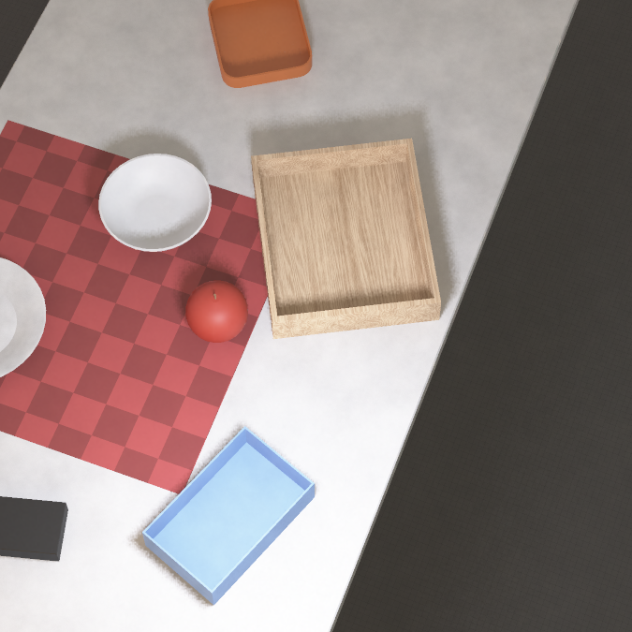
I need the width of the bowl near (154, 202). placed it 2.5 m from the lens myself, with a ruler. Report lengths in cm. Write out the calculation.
Distance from the camera = 250.0 cm (as stated)
Edges: (98, 202), (211, 202)
Size in pixels = 211 - 98 = 113 px
Focal length ~ 1900 px
Real size = distance from the camera * size in pixels / focal length = 250.0 * 113 / 1900 = 14.9 cm
